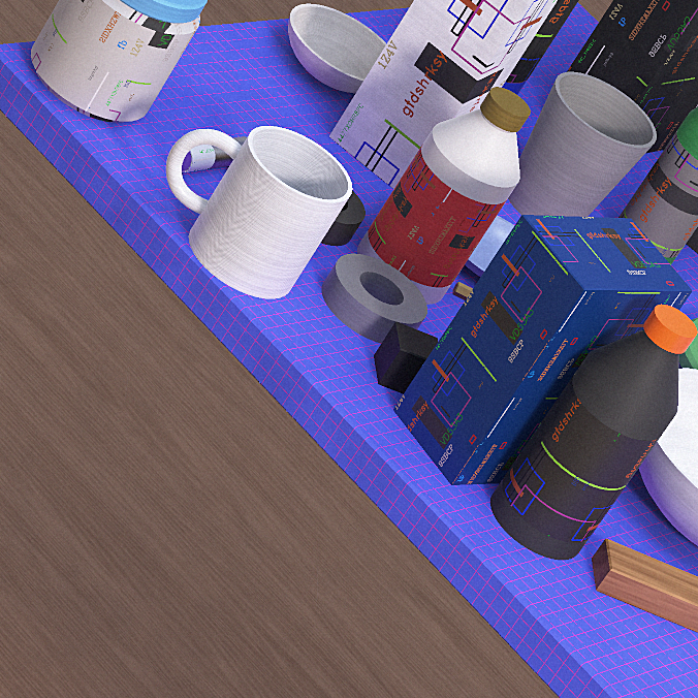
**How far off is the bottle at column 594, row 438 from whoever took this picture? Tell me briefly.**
Somewhere near 241 centimeters.

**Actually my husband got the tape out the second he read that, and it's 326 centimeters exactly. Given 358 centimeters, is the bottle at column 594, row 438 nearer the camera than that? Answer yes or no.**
yes

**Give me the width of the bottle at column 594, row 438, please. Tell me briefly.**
9 centimeters

